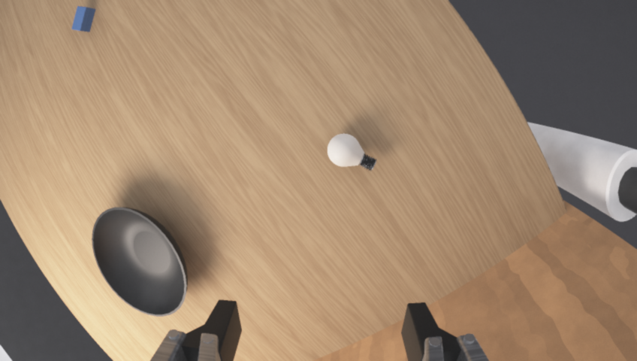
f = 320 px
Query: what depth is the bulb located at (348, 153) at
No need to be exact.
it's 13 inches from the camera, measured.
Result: 13 inches
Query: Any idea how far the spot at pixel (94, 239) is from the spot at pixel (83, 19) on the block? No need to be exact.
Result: 13 inches
